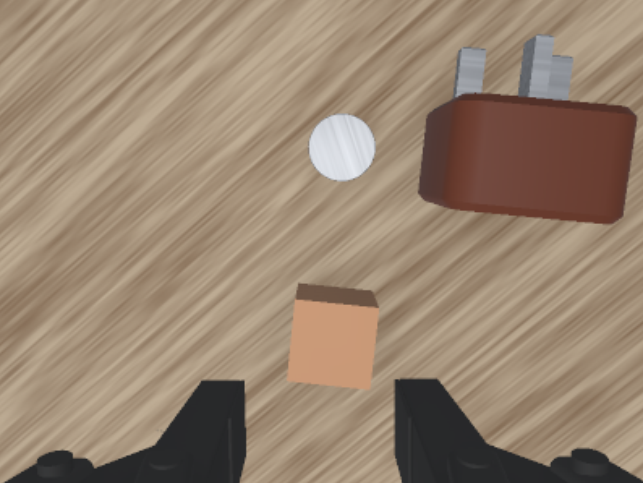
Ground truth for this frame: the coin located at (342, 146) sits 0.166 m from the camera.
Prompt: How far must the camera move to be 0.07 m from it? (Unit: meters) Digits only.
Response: 0.096

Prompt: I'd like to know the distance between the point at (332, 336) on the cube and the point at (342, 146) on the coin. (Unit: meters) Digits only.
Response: 0.053

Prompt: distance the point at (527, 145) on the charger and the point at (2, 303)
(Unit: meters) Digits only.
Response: 0.151

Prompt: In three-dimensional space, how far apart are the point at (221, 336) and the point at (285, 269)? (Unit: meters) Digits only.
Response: 0.028

